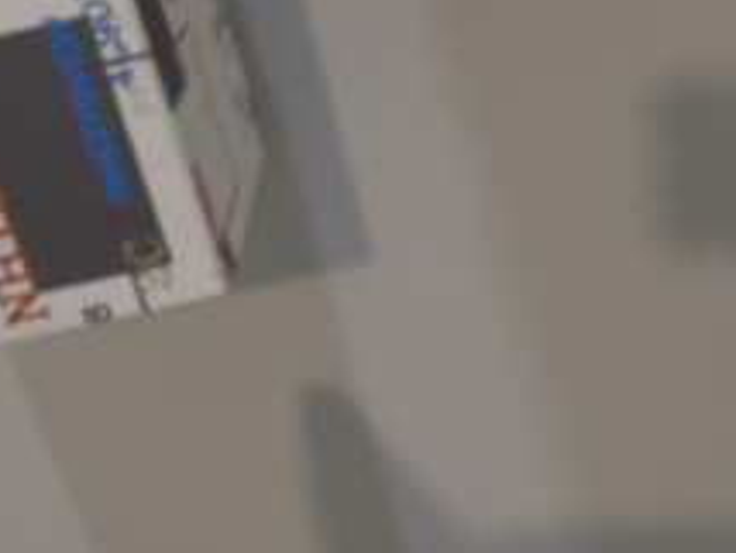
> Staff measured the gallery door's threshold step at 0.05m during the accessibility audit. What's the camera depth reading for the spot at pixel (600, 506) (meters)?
0.243 metres
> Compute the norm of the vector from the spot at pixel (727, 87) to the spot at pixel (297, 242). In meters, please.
0.081 metres
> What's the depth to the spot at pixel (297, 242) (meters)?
0.217 metres
